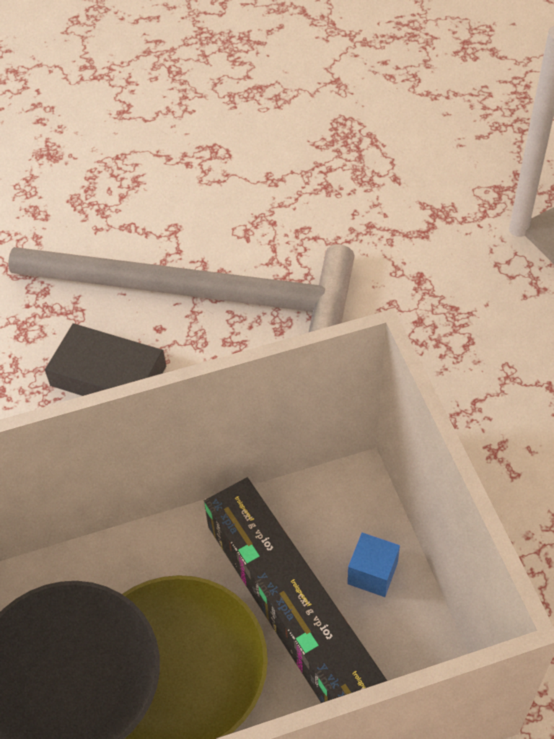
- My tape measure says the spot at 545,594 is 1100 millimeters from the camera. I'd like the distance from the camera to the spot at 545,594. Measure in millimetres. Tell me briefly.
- The spot at 545,594 sits 1100 millimeters from the camera.
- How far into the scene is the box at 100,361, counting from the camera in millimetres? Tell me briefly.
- The range from the camera to the box at 100,361 is 1237 millimeters.
